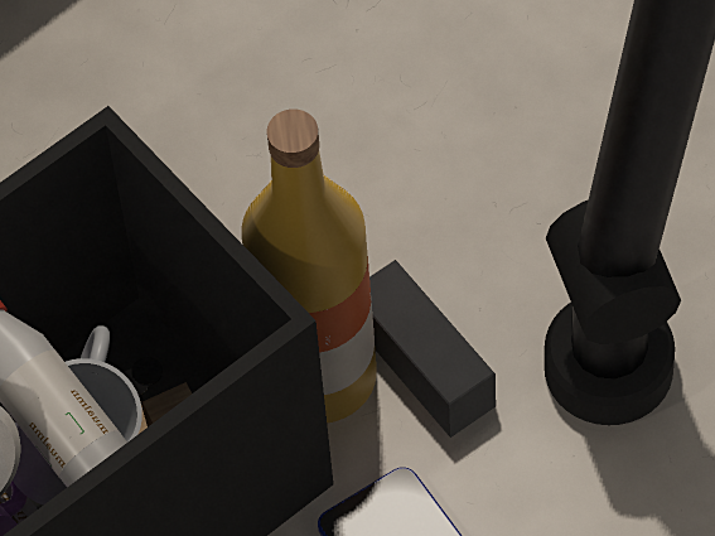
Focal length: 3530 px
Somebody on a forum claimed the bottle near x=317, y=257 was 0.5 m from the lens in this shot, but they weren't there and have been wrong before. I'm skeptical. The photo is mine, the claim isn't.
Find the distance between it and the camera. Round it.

2.1 m

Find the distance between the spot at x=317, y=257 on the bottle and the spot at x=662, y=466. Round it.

0.3 m

